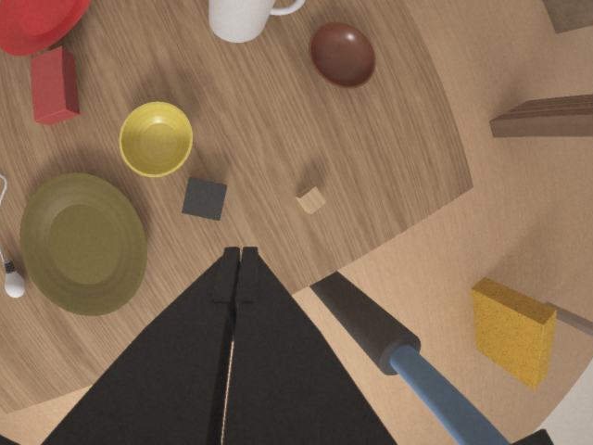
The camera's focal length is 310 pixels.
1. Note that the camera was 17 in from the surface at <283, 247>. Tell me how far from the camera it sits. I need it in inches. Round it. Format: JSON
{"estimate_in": 17}
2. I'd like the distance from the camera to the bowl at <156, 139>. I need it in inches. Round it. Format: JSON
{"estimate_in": 14}
